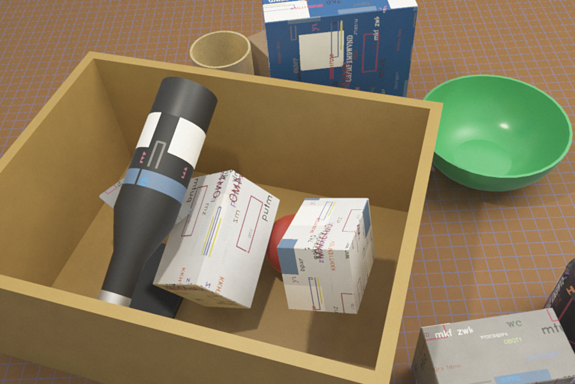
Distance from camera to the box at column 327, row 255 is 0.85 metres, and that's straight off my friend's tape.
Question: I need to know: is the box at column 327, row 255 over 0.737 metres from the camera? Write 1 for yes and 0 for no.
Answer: 1

